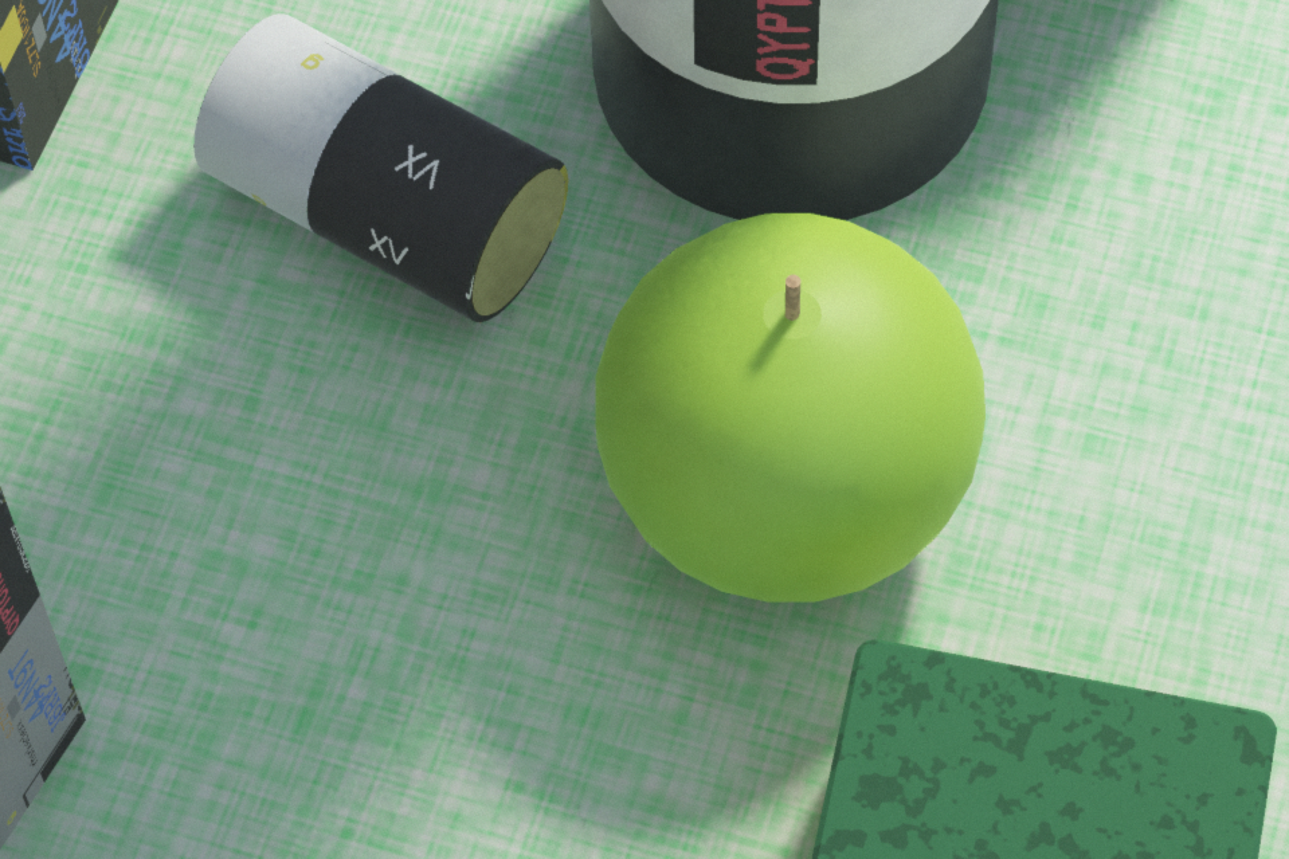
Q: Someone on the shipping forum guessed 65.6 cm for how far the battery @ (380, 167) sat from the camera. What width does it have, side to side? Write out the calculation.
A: Depth ≈ 65.0 cm
Opposite edges: (336, 243), (422, 87)
Span in pixels = √((422 − 336)² + (243 − 87)²) = 178 px
Focal length ≈ 3600 px
Physical span = depth × span in pixels ÷ focal length = 65.0 × 178 ÷ 3600 = 3.2 cm
